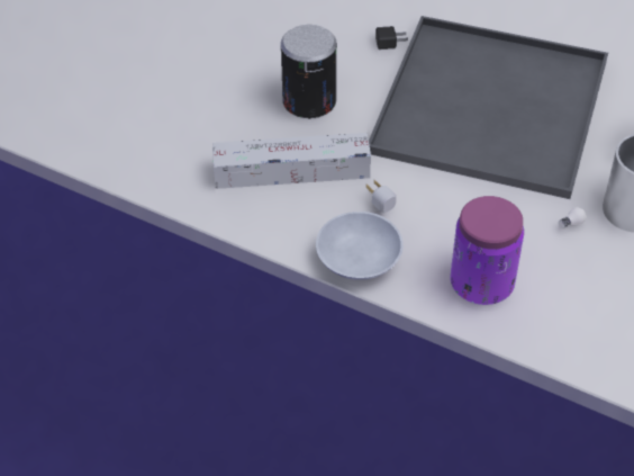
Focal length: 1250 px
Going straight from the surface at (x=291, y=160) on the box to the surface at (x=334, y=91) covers 0.15 m.
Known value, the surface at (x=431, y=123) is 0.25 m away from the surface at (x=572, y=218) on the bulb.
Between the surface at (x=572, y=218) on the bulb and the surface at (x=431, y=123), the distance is 0.25 m.
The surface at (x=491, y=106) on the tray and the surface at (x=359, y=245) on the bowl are 0.31 m apart.
